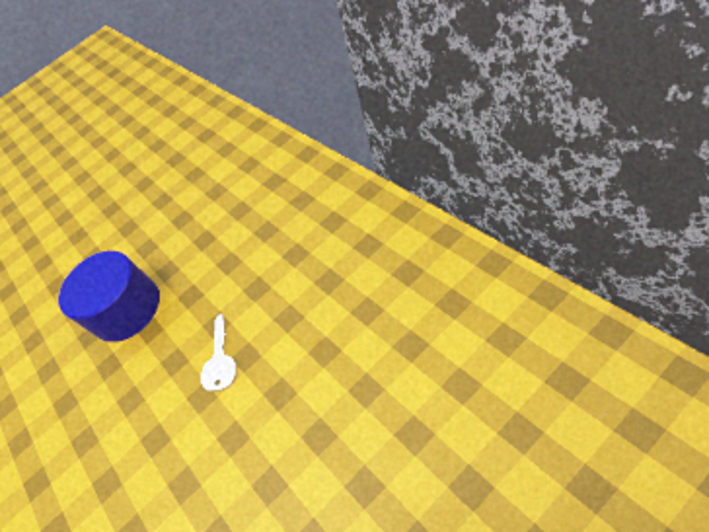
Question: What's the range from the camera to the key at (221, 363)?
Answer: Around 24 cm.

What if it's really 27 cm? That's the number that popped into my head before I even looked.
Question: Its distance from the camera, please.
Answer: Around 24 cm.

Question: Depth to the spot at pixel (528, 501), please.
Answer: Around 17.5 cm.

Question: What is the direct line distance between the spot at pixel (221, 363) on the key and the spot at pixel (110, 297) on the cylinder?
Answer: Around 7.4 cm.

